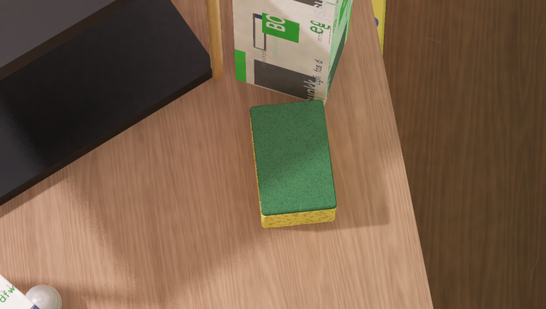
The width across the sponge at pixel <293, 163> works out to 5.8cm.
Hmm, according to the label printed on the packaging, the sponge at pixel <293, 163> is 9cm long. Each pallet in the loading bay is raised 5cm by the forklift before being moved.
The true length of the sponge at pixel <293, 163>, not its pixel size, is 9cm.
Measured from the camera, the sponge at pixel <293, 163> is 105.5cm away.
